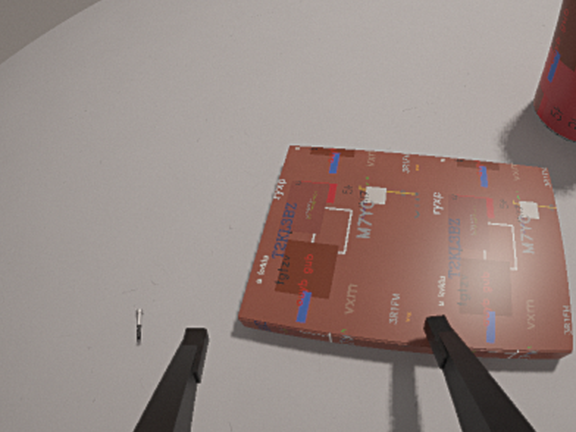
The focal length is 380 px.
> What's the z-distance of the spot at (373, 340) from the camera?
approx. 168 mm
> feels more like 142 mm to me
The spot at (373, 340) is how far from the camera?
approx. 168 mm
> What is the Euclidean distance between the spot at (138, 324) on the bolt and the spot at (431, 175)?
approx. 195 mm
